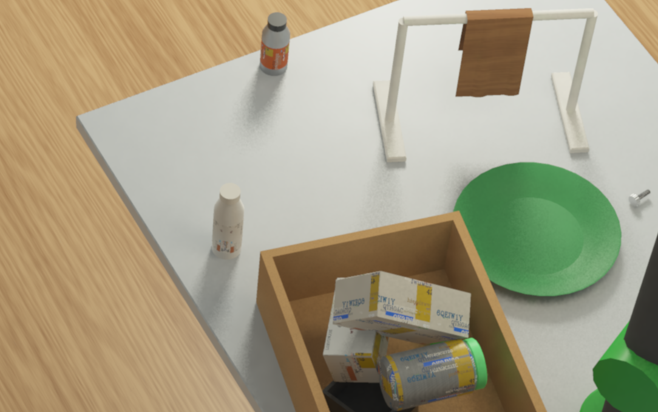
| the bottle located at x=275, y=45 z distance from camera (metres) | 3.62 |
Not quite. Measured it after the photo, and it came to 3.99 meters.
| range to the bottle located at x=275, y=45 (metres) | 3.99 |
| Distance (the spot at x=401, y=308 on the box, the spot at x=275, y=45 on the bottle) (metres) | 0.71 |
